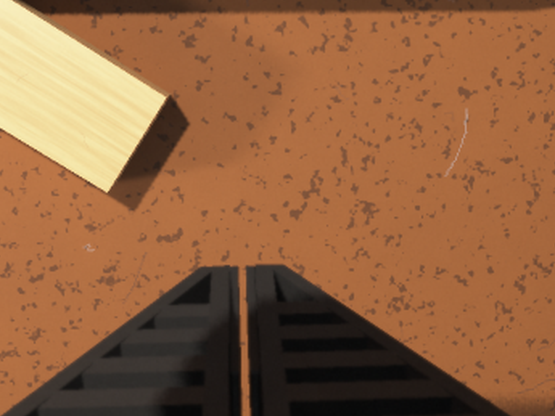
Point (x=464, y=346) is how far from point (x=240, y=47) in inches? The Euclidean distance from point (x=240, y=47) to point (x=464, y=346) measures 4.2 in.
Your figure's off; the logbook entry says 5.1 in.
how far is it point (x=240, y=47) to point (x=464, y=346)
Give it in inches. The straight-line distance between point (x=240, y=47) and point (x=464, y=346) is 5.1 in.
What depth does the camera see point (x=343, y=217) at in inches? Along the camera's viewing axis, point (x=343, y=217) is 9.6 in out.
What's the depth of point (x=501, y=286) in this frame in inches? Measured from the camera, point (x=501, y=286) is 9.9 in away.
